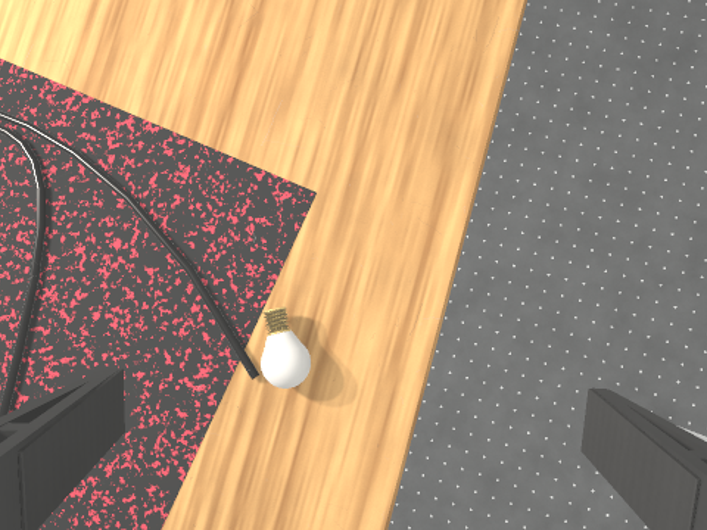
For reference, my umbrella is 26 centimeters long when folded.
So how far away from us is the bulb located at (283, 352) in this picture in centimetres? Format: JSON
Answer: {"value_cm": 27.8}
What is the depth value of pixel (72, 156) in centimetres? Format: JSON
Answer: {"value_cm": 32.8}
